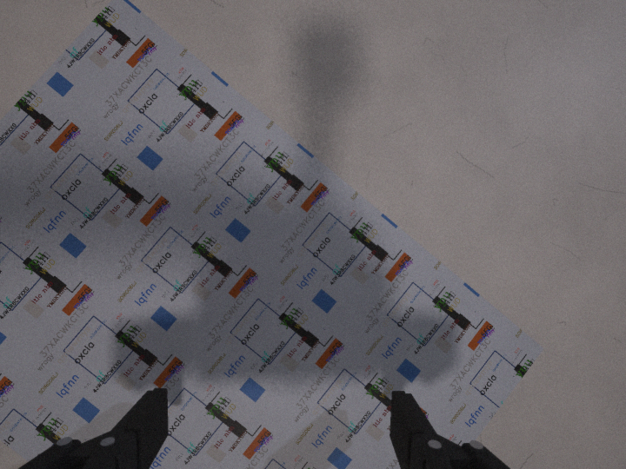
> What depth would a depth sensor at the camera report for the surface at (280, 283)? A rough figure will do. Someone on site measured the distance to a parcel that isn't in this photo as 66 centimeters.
20 centimeters
